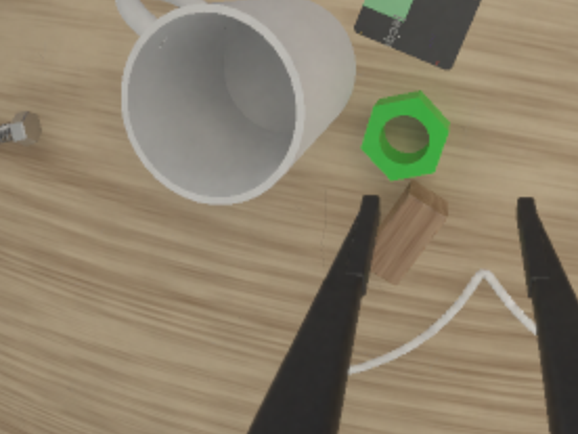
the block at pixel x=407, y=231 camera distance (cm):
29
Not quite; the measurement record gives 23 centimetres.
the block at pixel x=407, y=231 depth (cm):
23
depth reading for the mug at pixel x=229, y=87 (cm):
25
